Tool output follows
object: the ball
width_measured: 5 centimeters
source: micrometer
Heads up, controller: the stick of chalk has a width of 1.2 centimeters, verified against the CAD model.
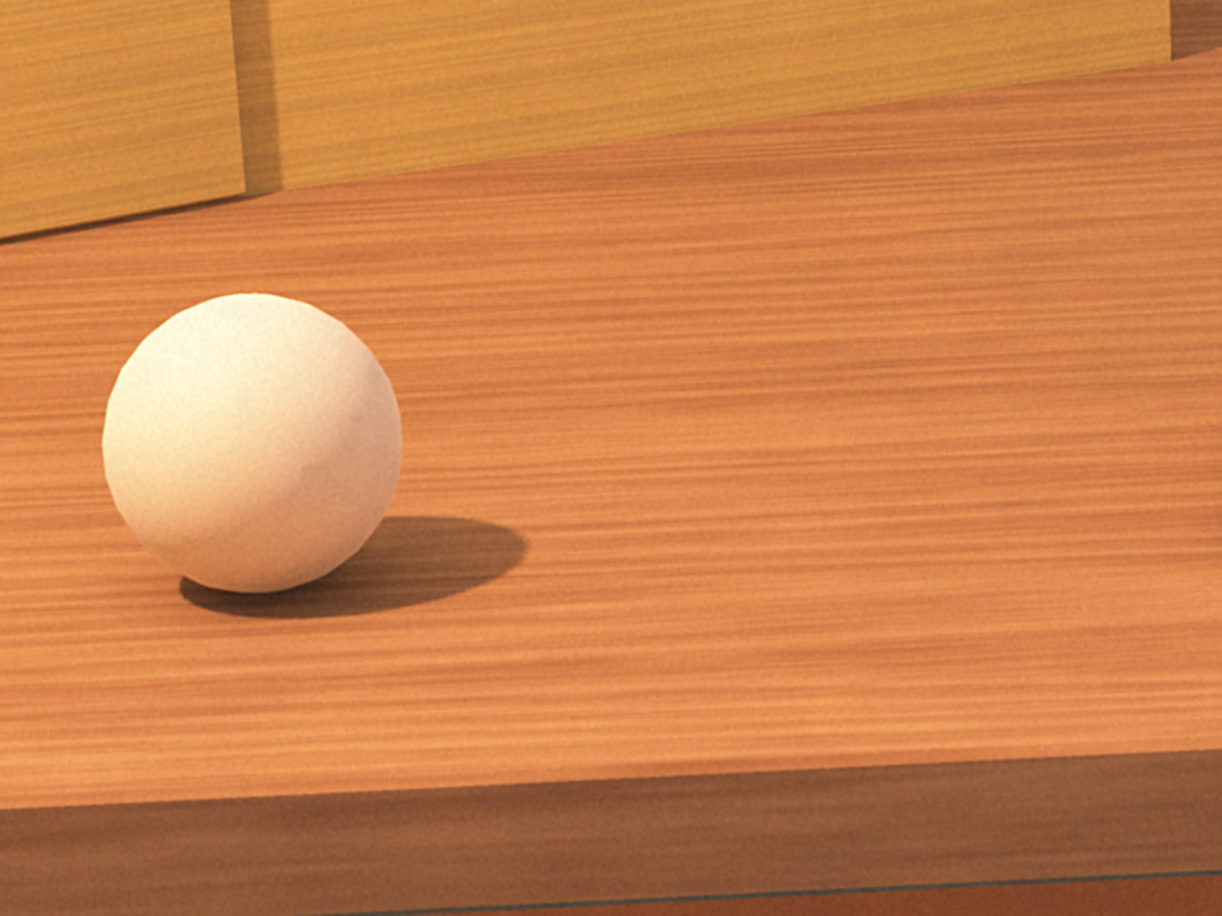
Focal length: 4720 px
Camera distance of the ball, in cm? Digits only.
78
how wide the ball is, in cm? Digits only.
5
